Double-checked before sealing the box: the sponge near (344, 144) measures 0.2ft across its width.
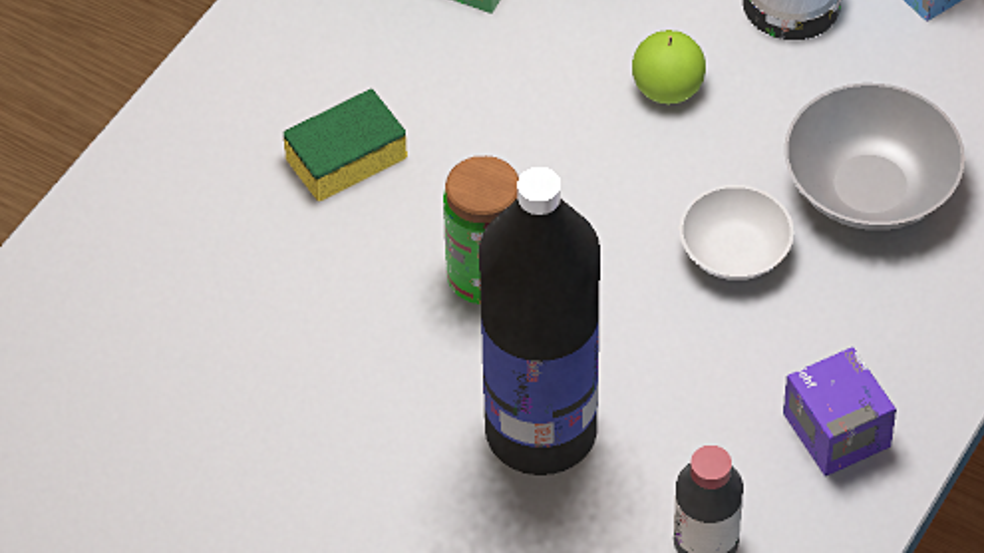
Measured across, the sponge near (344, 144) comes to 0.2ft.
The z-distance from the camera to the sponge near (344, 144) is 8.1ft.
